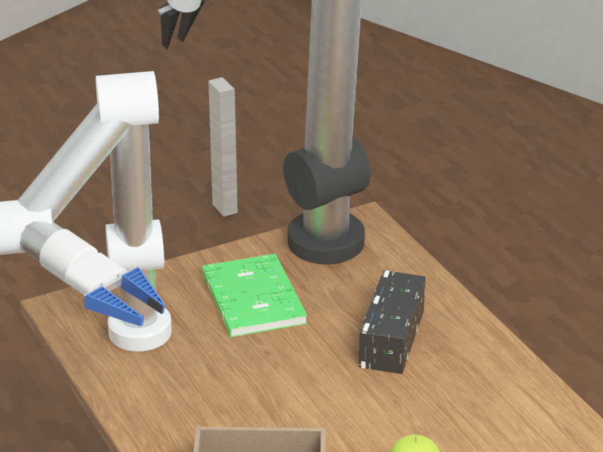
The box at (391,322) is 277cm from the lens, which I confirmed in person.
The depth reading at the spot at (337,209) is 302cm.
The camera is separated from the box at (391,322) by 277cm.
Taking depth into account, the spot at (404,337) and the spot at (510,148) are 233cm apart.
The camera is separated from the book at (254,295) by 293cm.
